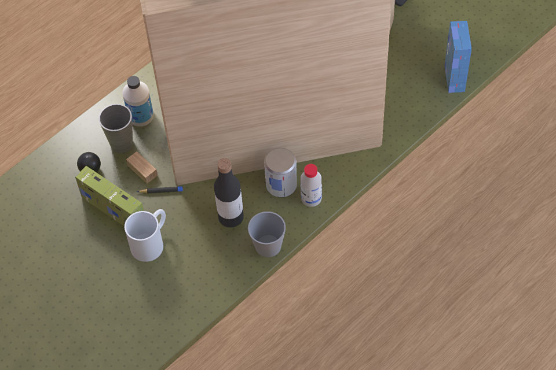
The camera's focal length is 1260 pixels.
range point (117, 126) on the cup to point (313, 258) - 1.01 meters
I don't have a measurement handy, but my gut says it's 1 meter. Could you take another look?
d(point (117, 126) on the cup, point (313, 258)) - 1.01 meters
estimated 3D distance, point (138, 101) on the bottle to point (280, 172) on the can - 0.4 meters
